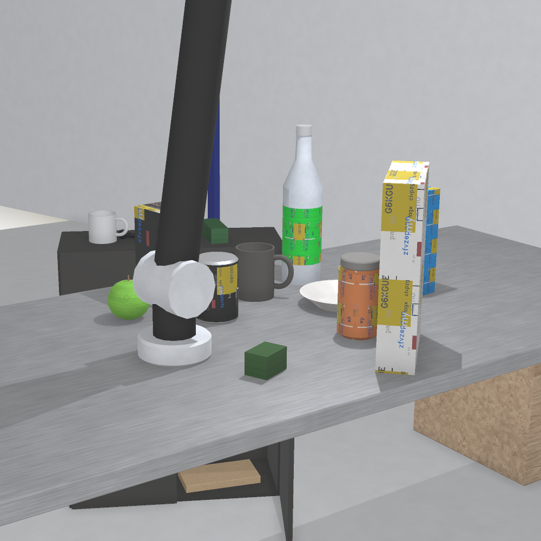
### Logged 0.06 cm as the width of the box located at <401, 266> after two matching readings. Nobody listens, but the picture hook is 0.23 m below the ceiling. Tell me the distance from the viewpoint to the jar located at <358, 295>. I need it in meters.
Approx. 1.65 m

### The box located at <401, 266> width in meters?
0.06 cm can't be right. It looks like about 0.06 m.

